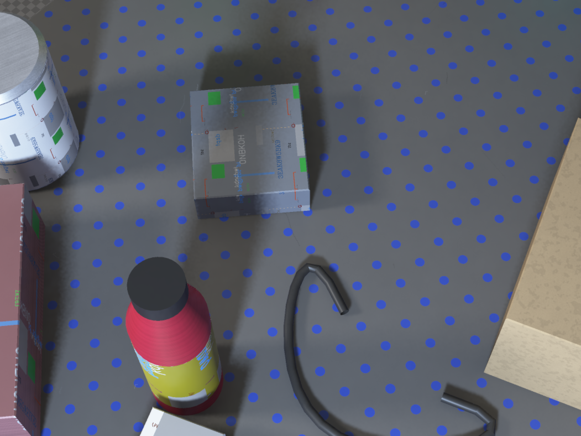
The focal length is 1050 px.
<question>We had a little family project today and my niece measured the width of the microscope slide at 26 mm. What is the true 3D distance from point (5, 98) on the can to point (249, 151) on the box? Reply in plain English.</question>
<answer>About 163 mm apart.</answer>
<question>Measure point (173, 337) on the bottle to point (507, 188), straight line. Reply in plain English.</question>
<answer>My estimate is 283 mm.</answer>
